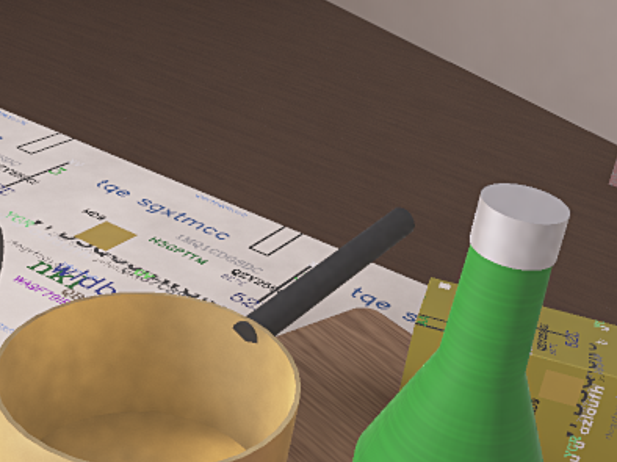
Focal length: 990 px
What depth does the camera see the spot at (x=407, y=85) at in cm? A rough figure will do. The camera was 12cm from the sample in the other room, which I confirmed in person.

Roughly 334cm

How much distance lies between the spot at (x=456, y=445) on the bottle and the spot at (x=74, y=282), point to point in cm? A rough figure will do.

Roughly 53cm

